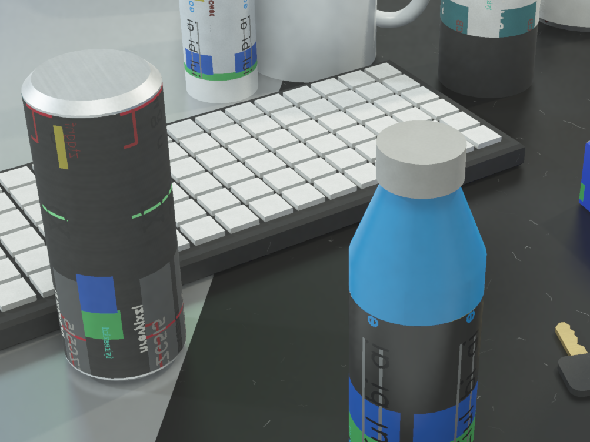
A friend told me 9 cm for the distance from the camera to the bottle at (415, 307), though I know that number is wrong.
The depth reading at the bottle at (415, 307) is 42 cm.
